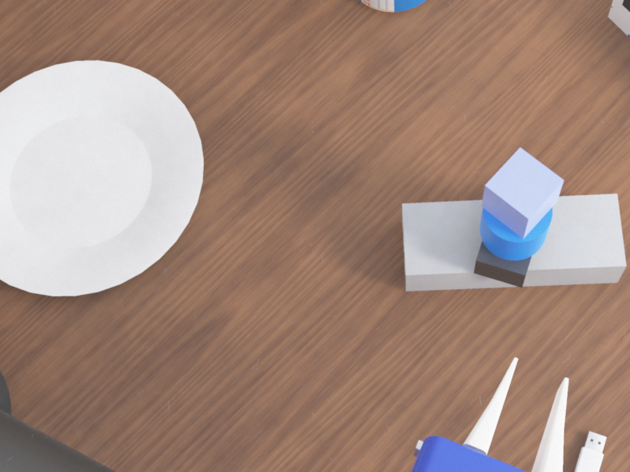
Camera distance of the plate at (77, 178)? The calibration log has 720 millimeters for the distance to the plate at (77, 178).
720 millimeters
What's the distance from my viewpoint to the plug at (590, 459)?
632 millimeters
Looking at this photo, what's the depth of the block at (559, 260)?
650 millimeters
